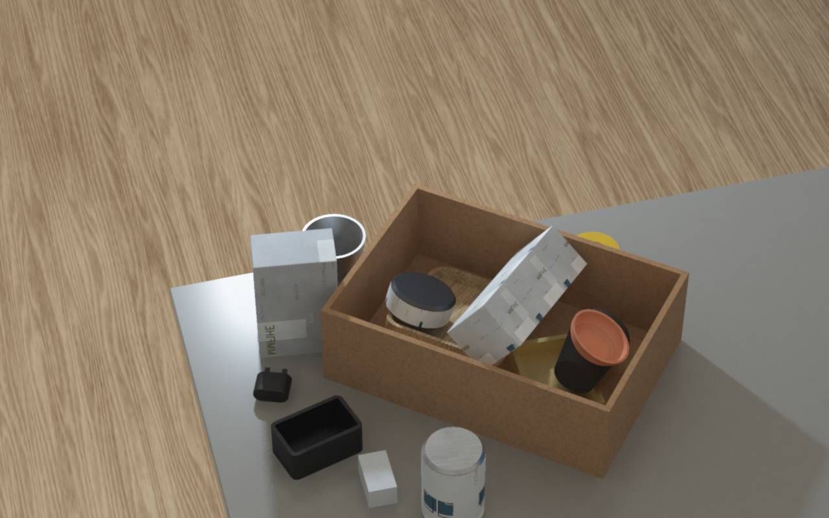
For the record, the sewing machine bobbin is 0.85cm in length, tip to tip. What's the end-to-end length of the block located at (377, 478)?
It comes to about 6cm.
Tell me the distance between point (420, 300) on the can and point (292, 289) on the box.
I get 16cm.
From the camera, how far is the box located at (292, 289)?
The depth is 263cm.
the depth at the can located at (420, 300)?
Depth: 263cm.
